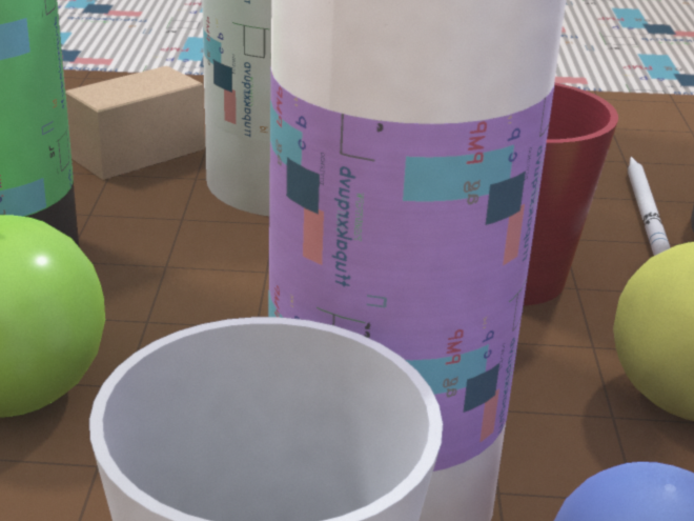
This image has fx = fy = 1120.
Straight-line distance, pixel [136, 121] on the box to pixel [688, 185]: 0.29 m.
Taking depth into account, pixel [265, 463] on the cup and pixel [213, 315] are 0.162 m apart.
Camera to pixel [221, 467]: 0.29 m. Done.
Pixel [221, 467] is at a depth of 0.29 m.
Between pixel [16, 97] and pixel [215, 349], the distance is 0.173 m.
